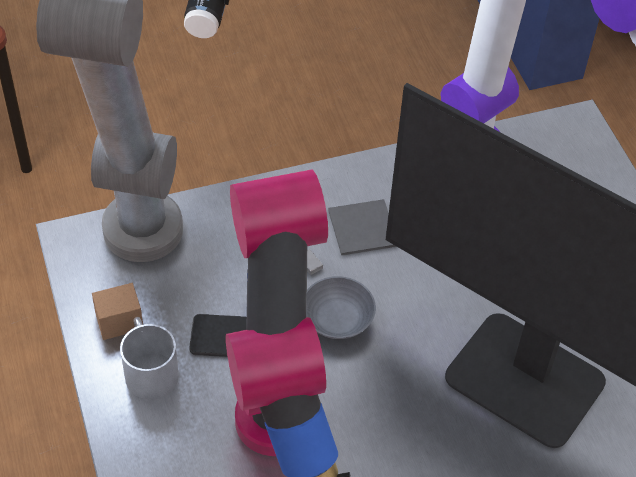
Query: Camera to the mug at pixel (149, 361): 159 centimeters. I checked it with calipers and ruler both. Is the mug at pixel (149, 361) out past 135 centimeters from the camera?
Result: yes
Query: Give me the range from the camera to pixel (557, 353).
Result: 161 centimeters
